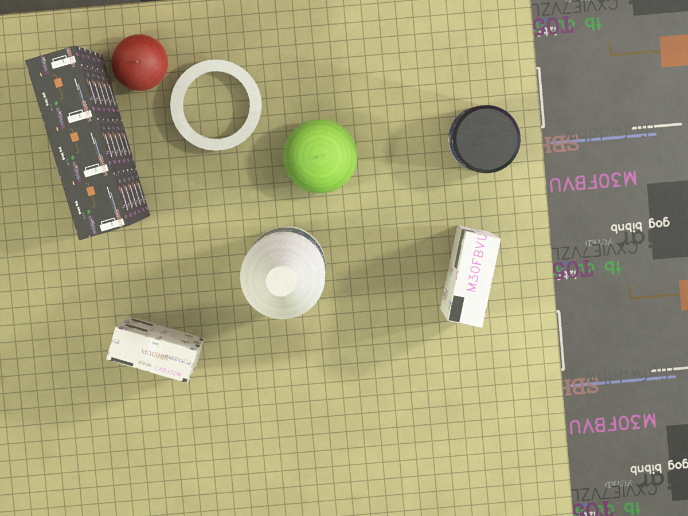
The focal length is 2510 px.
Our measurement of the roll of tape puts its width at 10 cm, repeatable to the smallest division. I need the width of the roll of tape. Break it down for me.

Actual size = 10.0 cm (given)
Answer: 10.0 cm
